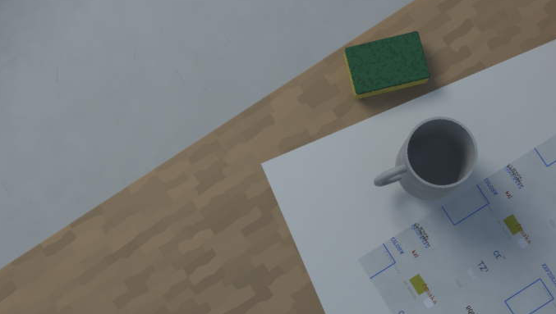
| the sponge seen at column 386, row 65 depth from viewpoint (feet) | 4.2 |
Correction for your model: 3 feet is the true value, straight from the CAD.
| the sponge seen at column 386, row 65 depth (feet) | 3 |
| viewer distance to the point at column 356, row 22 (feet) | 4.7 |
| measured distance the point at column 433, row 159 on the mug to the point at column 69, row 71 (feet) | 2.2 |
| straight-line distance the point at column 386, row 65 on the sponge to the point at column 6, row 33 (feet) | 2.4 |
